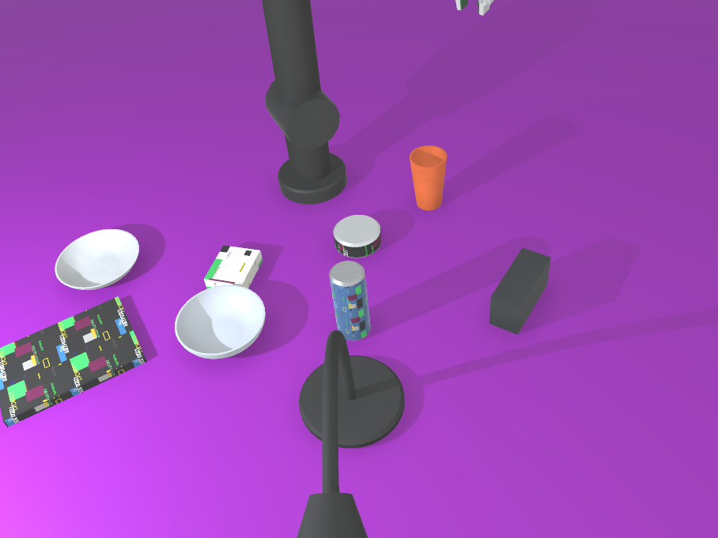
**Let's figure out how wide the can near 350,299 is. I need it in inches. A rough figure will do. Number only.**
2

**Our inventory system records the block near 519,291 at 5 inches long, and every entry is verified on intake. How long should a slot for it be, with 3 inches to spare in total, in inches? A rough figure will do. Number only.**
8

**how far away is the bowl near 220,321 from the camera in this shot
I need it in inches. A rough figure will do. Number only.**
44

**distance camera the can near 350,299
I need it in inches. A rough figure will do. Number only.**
39

